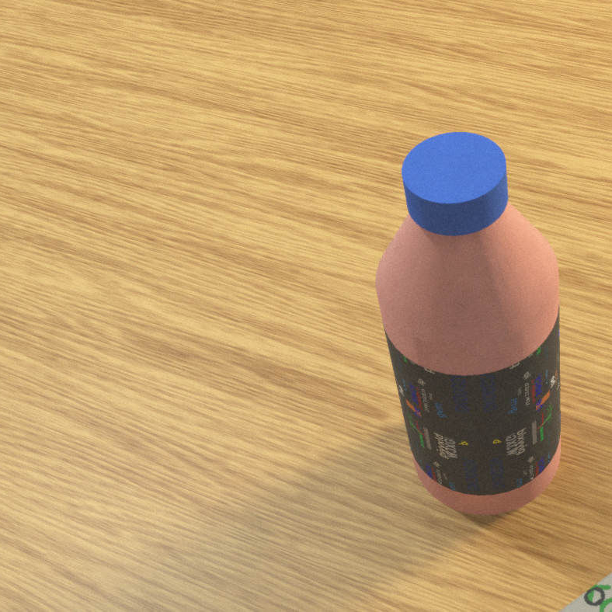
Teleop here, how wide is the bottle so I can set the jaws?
55 millimeters.

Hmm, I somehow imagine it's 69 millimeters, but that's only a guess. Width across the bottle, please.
55 millimeters.

